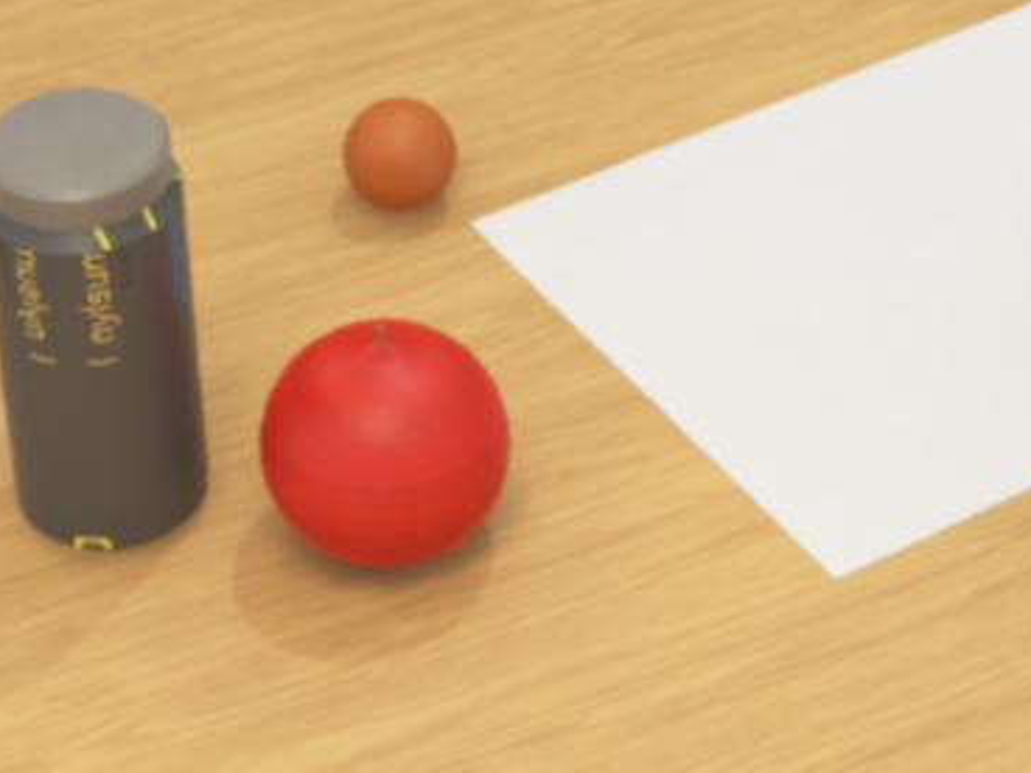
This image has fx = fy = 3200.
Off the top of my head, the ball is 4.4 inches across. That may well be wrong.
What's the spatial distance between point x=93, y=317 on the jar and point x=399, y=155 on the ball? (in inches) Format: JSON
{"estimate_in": 8.3}
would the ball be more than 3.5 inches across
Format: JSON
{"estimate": false}
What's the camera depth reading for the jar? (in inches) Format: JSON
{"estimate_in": 39.1}
